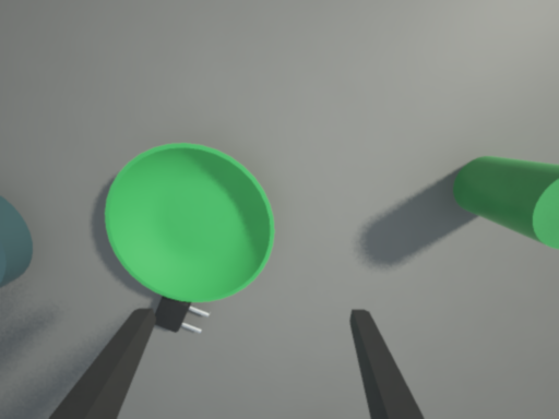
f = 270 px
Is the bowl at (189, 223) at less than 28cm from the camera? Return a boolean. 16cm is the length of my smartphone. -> true
